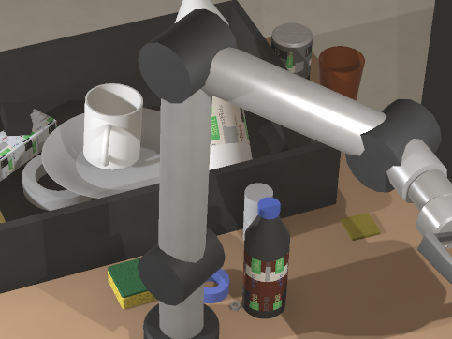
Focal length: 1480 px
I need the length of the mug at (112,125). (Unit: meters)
That's around 0.13 m.
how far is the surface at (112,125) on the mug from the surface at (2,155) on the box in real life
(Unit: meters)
I'd say 0.2 m.
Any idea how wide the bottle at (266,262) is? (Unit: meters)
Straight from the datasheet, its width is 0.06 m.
That's given as 0.06 m.
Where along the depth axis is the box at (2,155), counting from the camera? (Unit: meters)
It's 2.24 m away.
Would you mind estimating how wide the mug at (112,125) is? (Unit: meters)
0.08 m wide.
